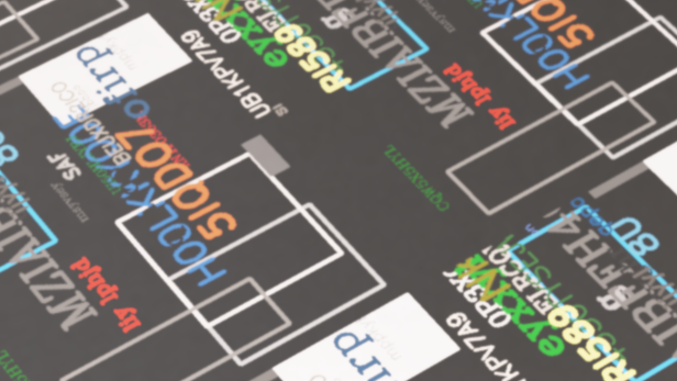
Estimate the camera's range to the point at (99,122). 324 mm
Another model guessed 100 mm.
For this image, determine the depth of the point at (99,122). 324 mm
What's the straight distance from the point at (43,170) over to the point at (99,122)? 10 mm
